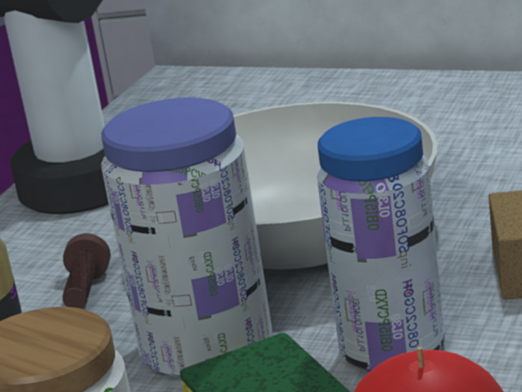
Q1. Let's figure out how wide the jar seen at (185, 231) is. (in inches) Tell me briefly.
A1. Roughly 3.1 inches.

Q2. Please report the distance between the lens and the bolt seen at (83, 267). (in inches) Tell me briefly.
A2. The bolt seen at (83, 267) sits about 37.1 inches away.

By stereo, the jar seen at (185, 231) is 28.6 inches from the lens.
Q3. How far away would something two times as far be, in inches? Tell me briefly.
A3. Going by the figure you gave, it's 57.2 inches.

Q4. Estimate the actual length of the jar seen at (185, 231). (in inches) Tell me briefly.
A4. 5.4 inches end to end.

